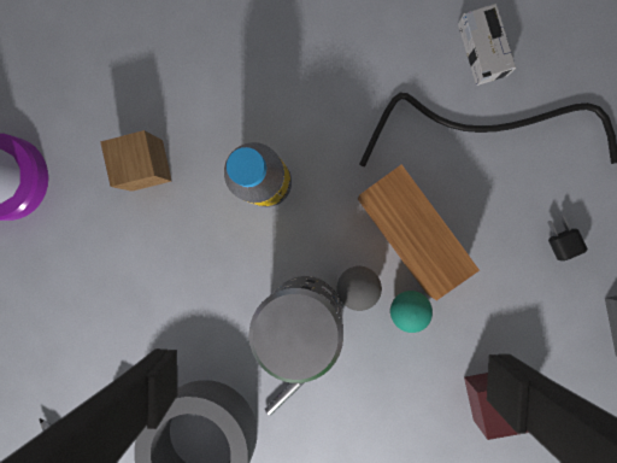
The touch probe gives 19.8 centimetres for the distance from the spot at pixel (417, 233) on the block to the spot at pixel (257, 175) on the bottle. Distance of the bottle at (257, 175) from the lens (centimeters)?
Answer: 45.4 centimetres
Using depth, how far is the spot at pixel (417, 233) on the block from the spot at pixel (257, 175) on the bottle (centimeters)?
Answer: 19.8 centimetres
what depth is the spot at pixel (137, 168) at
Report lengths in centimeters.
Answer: 54.5 centimetres
